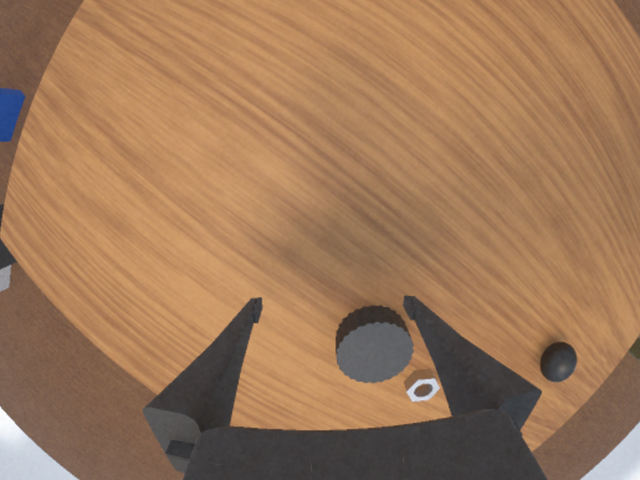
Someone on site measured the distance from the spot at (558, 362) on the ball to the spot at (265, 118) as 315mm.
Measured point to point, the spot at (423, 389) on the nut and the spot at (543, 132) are 233mm apart.
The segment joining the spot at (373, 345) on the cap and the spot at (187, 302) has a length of 144mm.
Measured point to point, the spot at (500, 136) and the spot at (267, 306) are 210mm apart.
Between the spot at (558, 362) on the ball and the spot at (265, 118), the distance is 315mm.
